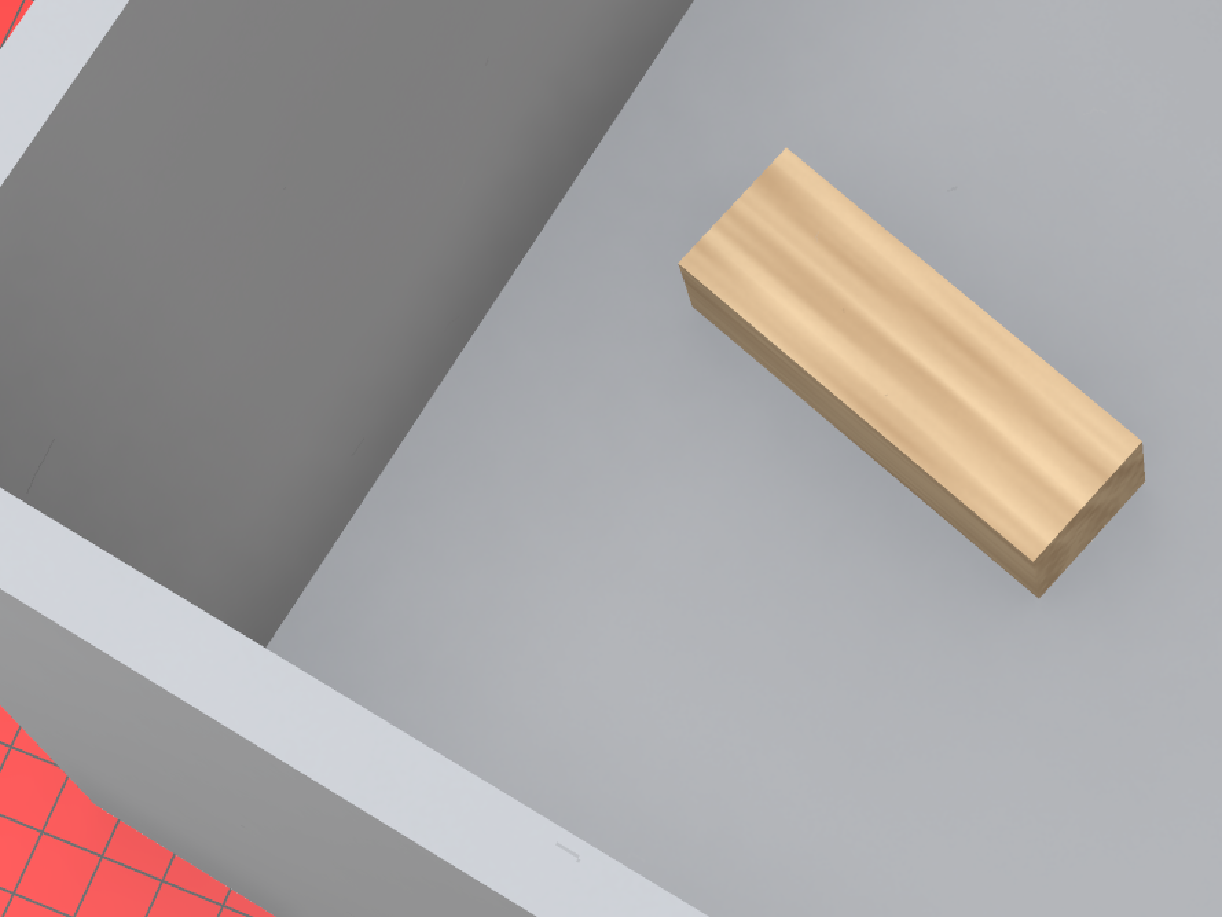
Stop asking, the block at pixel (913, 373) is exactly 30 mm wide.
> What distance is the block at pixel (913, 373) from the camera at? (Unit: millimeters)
The camera is 810 mm from the block at pixel (913, 373).
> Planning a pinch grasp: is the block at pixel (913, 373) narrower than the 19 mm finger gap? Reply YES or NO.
NO
